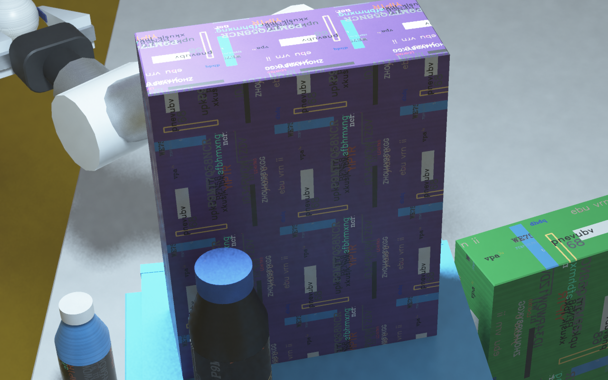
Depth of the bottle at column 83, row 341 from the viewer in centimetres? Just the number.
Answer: 110.1
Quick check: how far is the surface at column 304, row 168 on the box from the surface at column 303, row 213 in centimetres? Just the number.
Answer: 3.1
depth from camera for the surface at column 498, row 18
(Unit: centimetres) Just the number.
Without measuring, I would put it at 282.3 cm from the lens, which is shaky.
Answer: 175.8
